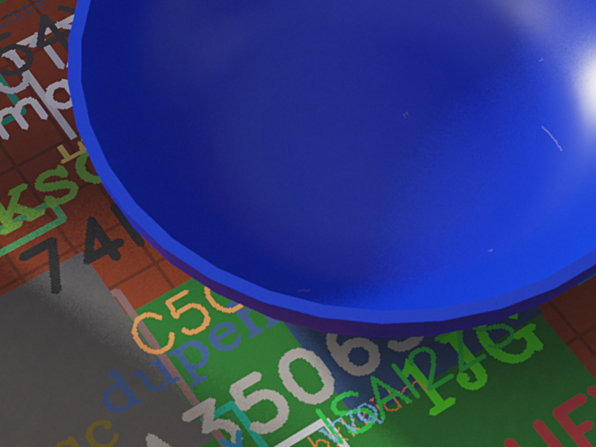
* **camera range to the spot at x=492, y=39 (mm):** 461
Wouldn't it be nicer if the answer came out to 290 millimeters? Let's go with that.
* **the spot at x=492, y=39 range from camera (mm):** 461
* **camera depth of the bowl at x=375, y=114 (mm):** 450
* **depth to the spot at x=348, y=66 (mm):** 458
